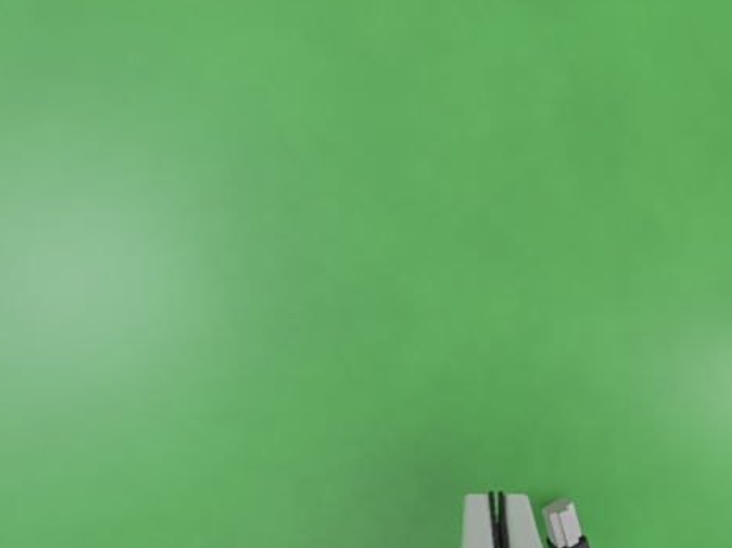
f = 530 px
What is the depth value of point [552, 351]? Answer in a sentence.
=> Along the camera's viewing axis, point [552, 351] is 8.6in out.
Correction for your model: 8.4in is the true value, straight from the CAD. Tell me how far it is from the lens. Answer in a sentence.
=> The camera depth at point [552, 351] is 8.4in.
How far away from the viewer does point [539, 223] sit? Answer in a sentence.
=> The camera depth at point [539, 223] is 8.3in.
